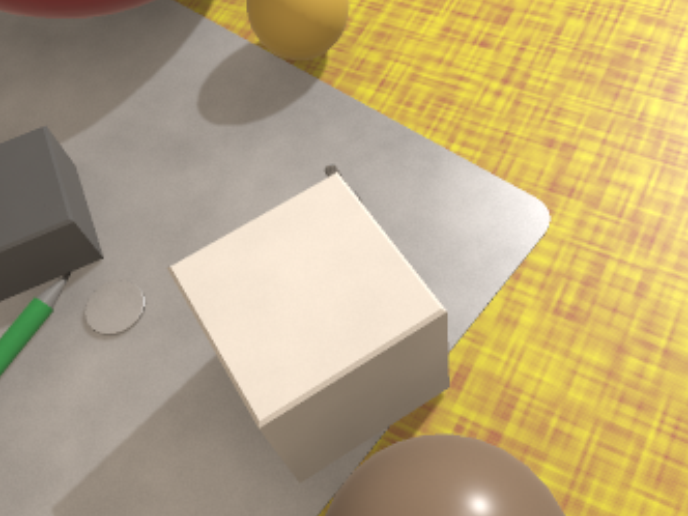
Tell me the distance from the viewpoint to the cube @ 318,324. about 197 millimeters
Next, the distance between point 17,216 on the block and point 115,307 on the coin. about 47 millimeters
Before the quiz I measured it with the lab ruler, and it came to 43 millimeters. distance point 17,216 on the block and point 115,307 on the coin 43 millimeters
